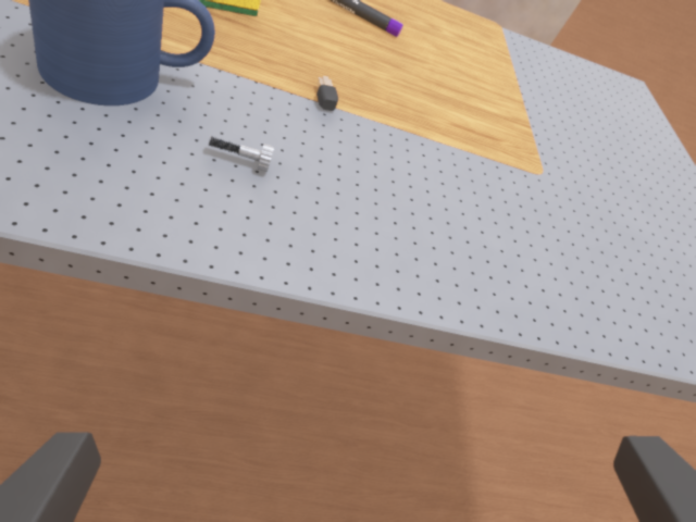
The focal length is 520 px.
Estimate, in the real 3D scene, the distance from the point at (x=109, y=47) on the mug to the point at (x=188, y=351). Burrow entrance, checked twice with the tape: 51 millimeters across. Somewhere around 761 millimeters.
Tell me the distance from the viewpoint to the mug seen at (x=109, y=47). Approximately 335 millimeters.
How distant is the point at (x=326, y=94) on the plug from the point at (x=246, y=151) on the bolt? About 113 millimeters.
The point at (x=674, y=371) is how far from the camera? 400 millimeters or so.
